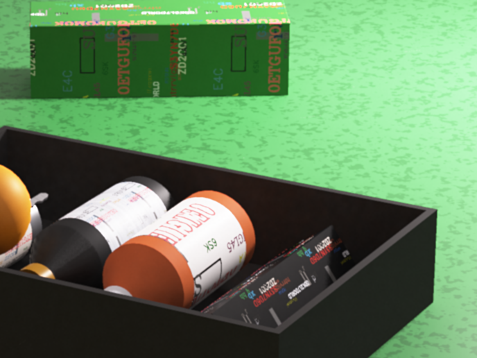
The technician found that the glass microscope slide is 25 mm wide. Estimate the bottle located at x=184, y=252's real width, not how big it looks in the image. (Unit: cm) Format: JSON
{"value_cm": 7}

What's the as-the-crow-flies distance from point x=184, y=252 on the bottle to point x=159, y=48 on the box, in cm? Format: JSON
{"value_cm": 54}

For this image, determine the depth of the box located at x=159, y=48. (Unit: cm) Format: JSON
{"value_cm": 236}

